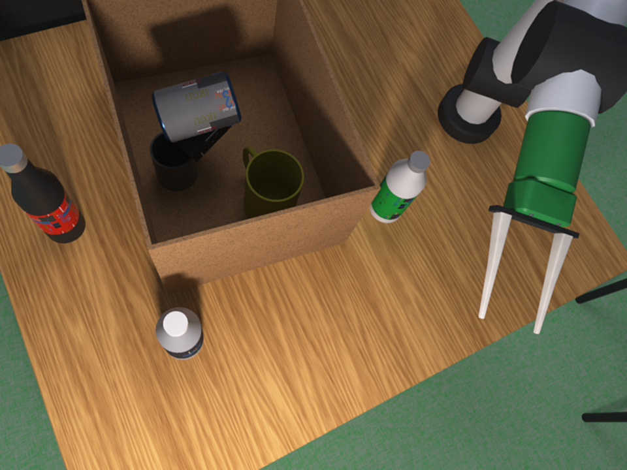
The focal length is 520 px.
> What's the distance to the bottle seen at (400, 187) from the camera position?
around 79.1 cm
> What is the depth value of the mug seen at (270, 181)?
around 89 cm
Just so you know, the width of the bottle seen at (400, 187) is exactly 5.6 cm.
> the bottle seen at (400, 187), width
5.6 cm
